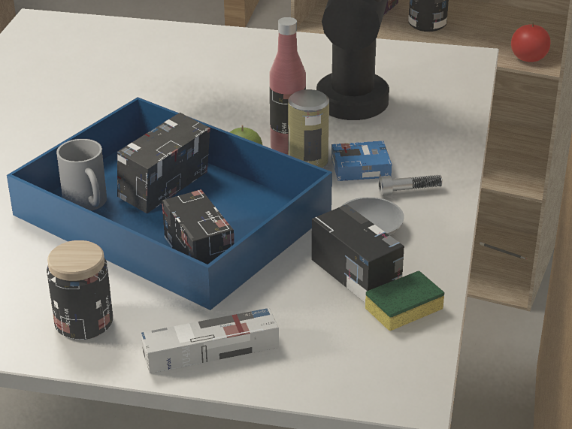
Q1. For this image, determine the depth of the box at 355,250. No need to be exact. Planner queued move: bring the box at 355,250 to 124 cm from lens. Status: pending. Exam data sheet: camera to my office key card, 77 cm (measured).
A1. 172 cm

